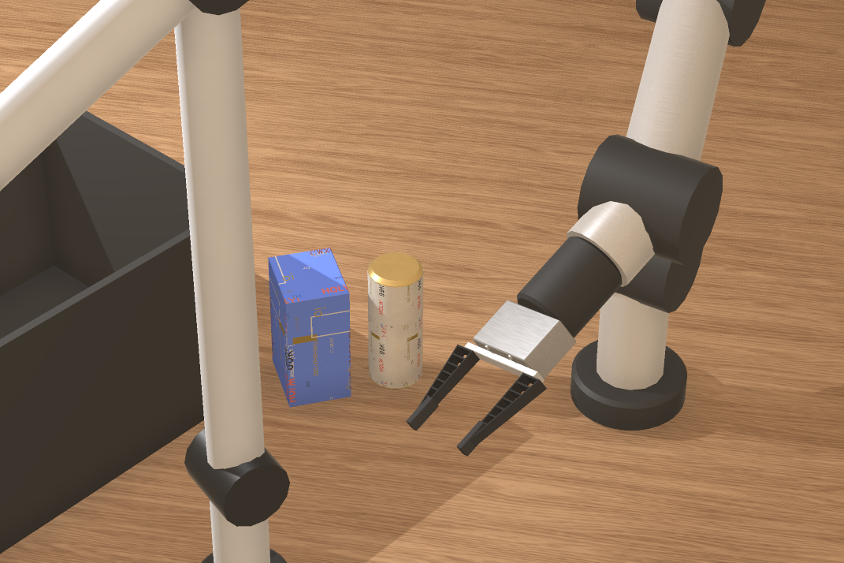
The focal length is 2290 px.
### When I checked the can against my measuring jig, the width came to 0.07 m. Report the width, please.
0.07 m.

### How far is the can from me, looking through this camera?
Approx. 2.94 m.

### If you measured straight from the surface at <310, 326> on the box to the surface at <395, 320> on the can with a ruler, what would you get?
Approx. 0.11 m.

